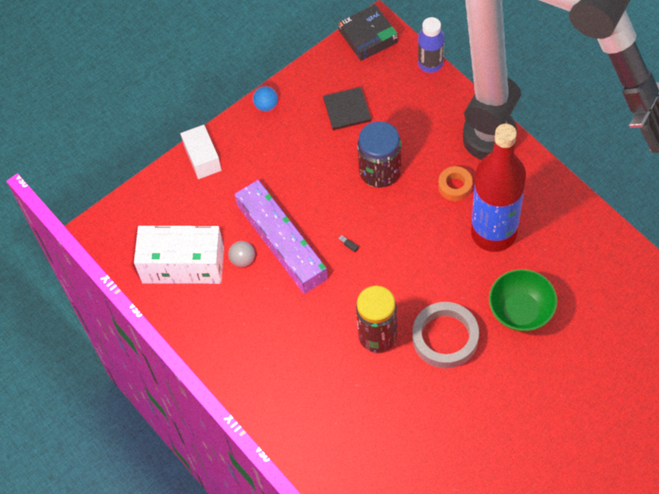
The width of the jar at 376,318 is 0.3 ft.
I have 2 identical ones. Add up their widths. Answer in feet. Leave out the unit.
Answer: 0.6
